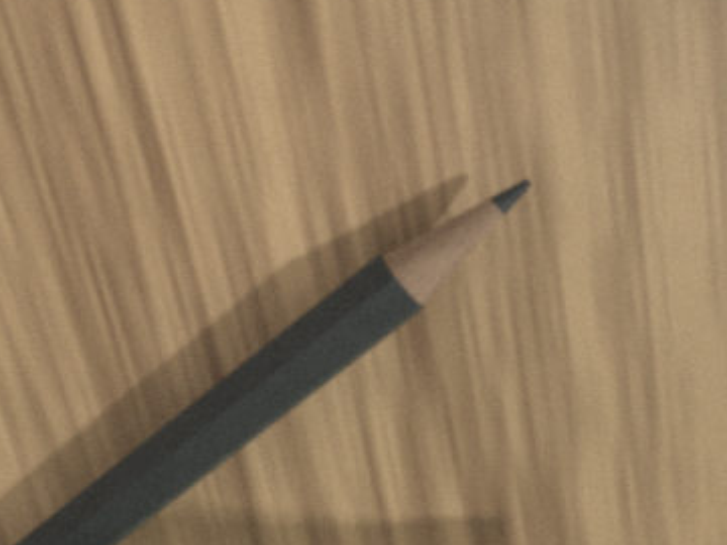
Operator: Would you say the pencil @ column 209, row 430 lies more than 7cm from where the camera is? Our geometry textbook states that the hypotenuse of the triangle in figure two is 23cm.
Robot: Yes
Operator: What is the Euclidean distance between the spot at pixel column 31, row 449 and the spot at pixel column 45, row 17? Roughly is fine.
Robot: 6cm
